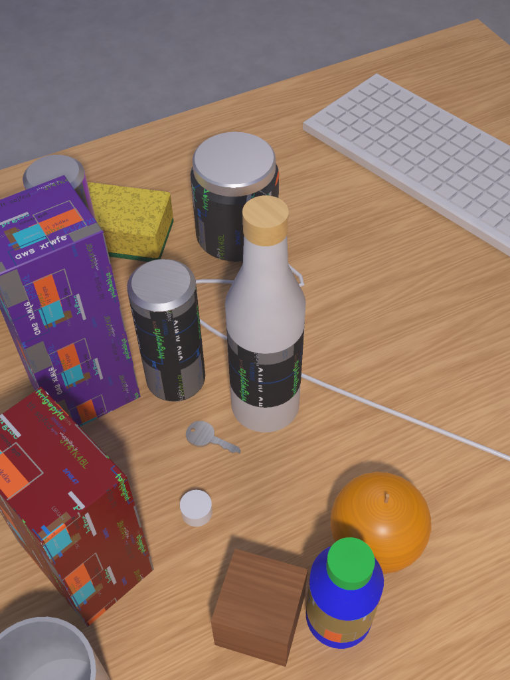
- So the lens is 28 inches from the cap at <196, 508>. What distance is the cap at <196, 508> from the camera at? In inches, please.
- 28 inches
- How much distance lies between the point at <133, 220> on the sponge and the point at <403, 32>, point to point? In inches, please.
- About 88.3 inches
